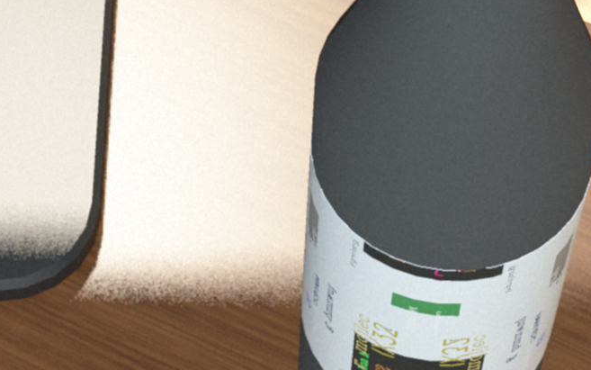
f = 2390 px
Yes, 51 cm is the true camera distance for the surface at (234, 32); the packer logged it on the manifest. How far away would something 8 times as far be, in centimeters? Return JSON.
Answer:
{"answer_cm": 408}
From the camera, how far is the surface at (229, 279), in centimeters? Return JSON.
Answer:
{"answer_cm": 48}
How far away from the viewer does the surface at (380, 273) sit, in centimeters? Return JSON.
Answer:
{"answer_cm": 39}
